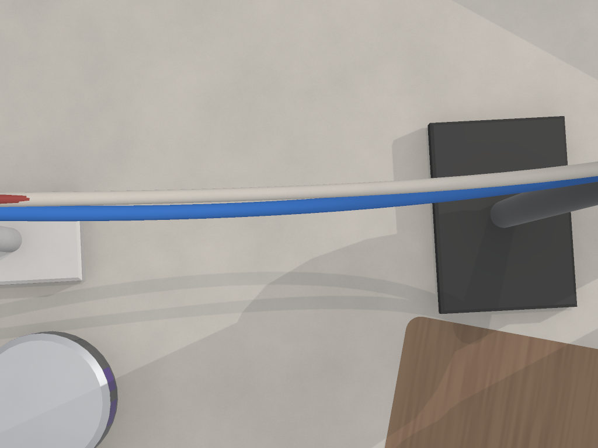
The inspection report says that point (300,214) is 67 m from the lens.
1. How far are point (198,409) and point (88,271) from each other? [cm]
My estimate is 11.4 cm.
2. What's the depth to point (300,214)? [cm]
Roughly 67.1 cm. The 67 m figure must have the wrong number or unit.
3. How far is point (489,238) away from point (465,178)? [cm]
Around 26.1 cm.
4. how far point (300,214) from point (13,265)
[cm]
My estimate is 18.5 cm.
